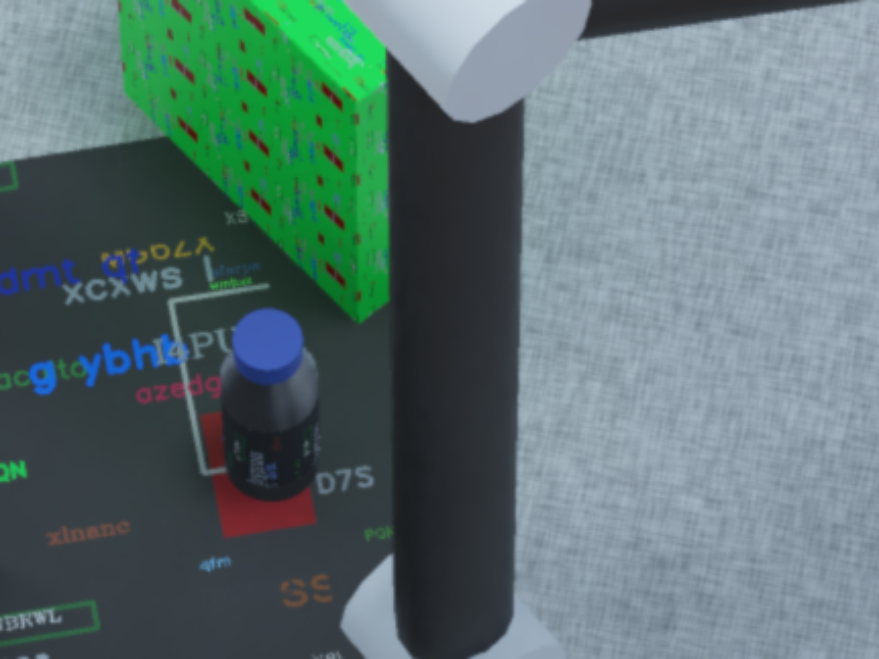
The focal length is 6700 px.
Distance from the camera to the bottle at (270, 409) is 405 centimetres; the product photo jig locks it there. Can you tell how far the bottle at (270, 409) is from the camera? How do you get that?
Distance from the camera ≈ 405.0 cm (your figure)
So the depth is 405.0 cm.
